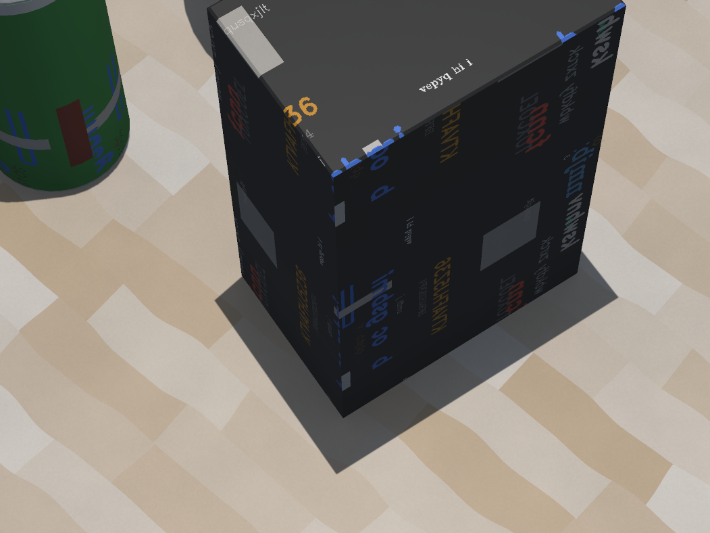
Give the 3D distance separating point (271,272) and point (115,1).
0.156 m

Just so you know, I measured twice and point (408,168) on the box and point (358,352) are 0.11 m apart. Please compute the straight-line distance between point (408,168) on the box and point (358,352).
0.11 m

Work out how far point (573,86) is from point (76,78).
0.182 m

